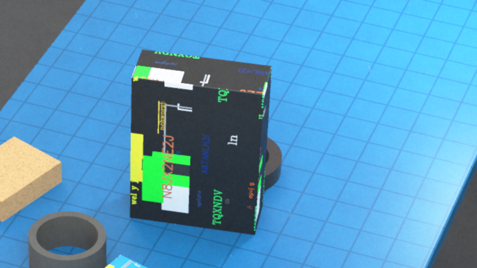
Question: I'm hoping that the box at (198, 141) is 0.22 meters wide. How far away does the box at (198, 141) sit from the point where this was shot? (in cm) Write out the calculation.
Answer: Actual span ≈ 16.7 cm
Edges: (131, 137), (266, 146)
Span in the image = √((266 − 131)² + (146 − 137)²) = 135 px
Focal length ≈ 2060 px
Distance from the camera = focal length × actual span ÷ span in the image = 2060 × 16.7 ÷ 135 = 254.8 cm
